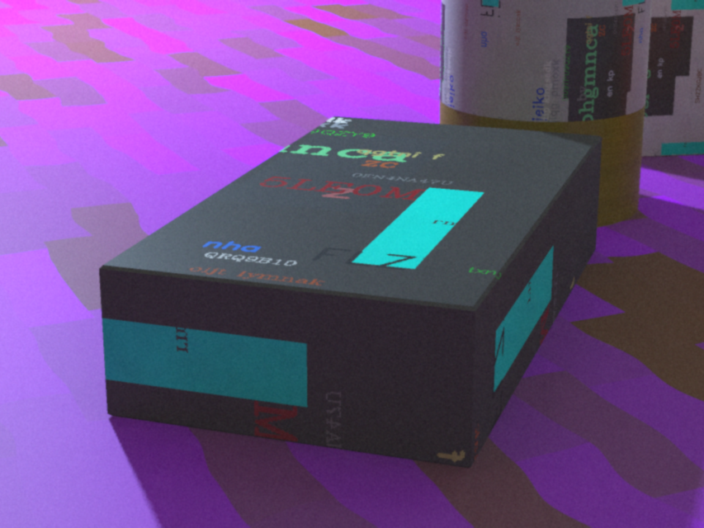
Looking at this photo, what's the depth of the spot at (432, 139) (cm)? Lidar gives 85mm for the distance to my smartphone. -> 48.5 cm.
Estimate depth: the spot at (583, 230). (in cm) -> 47.3 cm.
